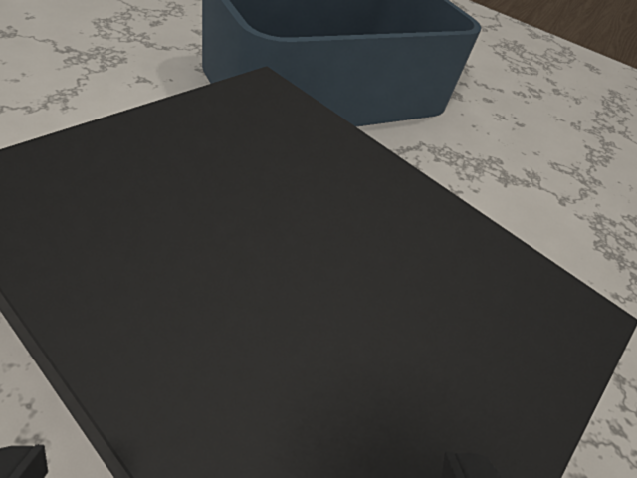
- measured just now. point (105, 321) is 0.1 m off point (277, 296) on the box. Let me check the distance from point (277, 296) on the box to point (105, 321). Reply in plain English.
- I get 0.1 m.
